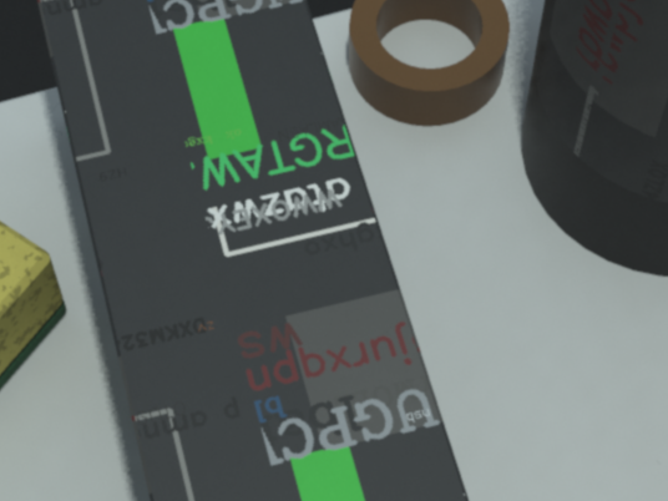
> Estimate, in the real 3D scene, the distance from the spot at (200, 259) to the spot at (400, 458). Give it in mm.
70 mm
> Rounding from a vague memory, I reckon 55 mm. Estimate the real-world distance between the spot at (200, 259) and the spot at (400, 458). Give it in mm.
70 mm
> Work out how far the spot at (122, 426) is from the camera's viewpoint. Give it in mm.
460 mm
